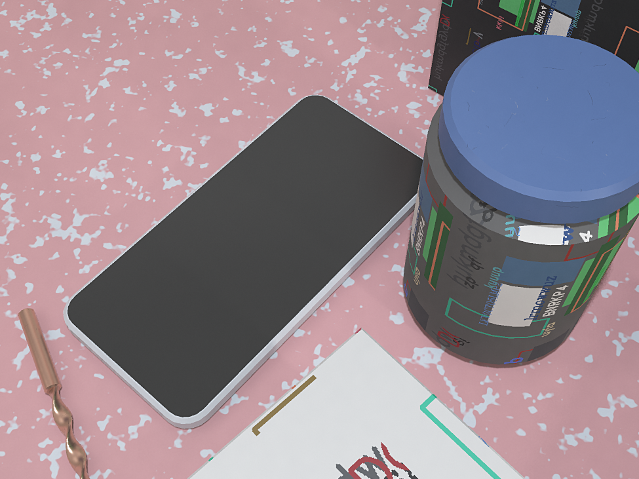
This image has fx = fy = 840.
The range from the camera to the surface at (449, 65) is 38.2 cm.
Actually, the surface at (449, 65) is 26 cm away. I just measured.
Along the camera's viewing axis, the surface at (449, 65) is 26 cm out.
